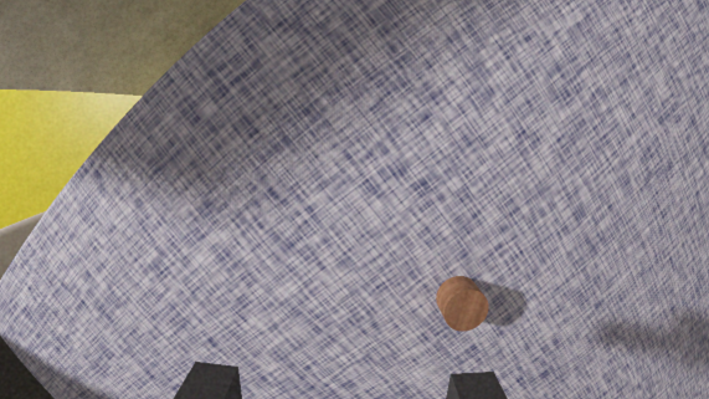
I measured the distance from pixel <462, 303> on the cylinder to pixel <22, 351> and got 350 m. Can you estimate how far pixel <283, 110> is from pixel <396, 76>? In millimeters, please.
65 mm
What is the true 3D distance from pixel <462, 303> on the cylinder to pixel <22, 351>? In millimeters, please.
350 m can't be right. It looks like about 353 mm.
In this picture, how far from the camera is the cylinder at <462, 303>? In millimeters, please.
220 mm
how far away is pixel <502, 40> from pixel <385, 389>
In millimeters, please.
236 mm
